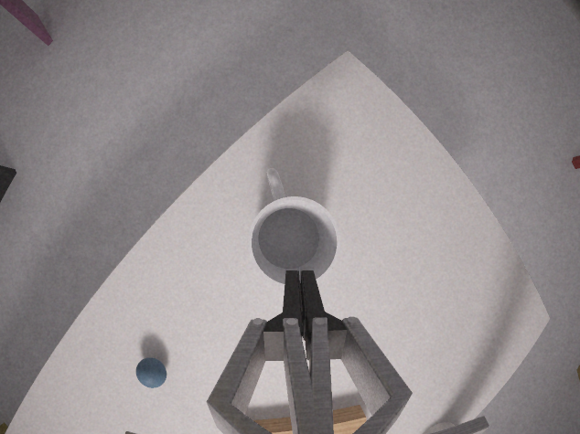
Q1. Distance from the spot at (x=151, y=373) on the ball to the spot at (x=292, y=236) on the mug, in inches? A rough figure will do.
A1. approximately 10 in

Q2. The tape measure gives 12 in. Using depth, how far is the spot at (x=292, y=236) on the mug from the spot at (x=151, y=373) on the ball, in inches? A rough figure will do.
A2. 12 in

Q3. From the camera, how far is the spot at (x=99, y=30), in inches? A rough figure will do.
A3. approximately 53 in

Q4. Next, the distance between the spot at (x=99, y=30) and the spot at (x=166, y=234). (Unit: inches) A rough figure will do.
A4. approximately 80 in

